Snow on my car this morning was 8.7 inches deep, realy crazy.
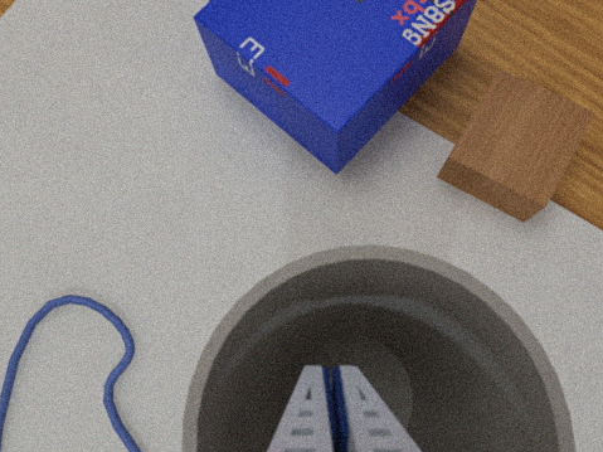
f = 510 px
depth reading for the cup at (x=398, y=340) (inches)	7
